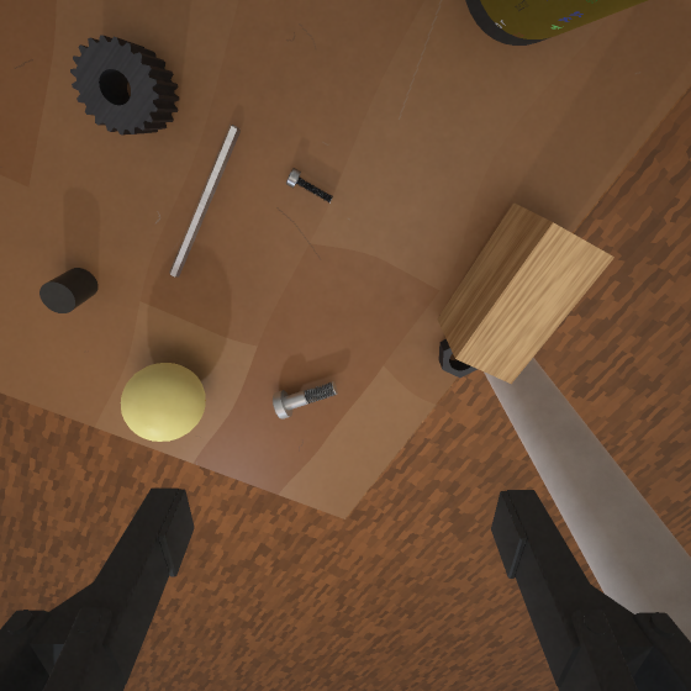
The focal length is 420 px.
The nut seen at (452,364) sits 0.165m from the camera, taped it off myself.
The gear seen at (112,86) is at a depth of 0.117m.
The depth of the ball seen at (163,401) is 0.147m.
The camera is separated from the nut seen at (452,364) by 0.165m.
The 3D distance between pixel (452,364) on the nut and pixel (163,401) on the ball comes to 0.108m.
